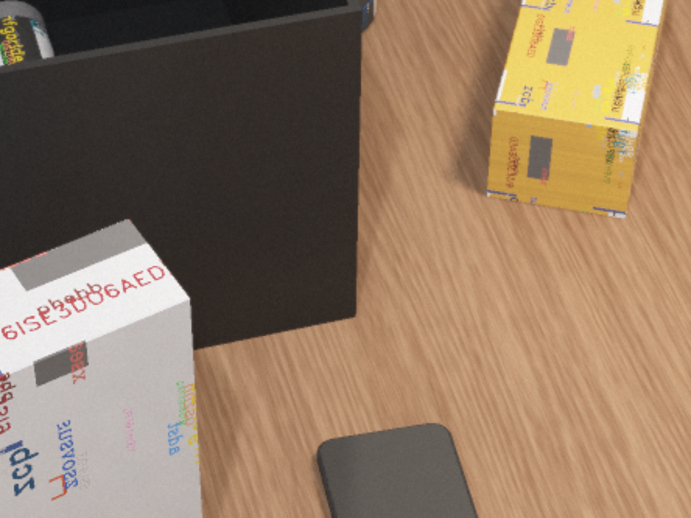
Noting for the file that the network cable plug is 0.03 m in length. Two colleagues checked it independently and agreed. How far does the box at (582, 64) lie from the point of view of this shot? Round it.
1.3 m
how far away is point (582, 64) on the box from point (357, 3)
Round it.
0.24 m
